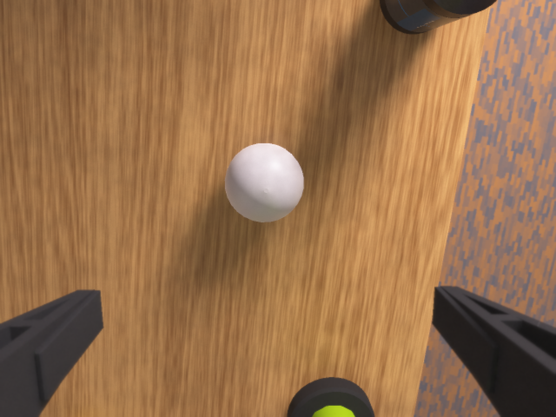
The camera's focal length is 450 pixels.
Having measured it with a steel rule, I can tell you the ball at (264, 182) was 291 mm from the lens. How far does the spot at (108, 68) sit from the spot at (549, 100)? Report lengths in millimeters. 1164
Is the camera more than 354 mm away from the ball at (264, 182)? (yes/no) no
